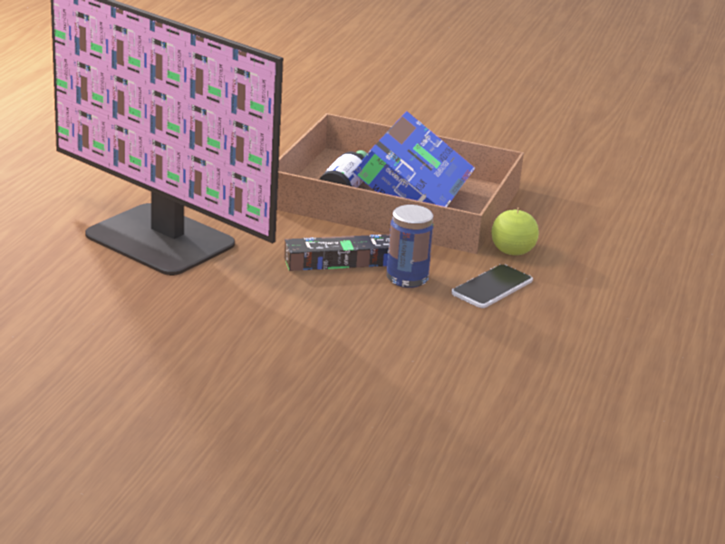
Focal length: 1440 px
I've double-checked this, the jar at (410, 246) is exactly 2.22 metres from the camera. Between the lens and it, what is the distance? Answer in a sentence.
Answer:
Measured from the camera, the jar at (410, 246) is 2.22 metres away.
